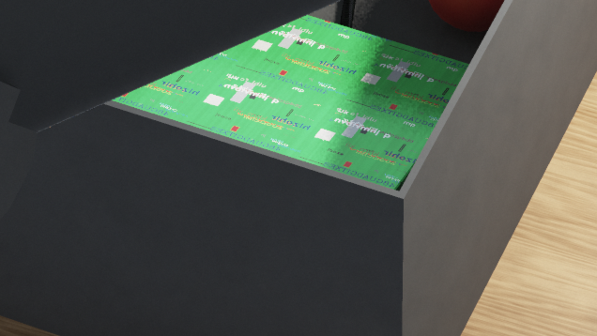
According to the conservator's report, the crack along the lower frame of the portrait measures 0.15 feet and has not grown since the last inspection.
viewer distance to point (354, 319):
5.7 feet.
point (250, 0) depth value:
4.2 feet.
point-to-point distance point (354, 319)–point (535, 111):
0.7 feet.
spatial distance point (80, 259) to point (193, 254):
0.3 feet.
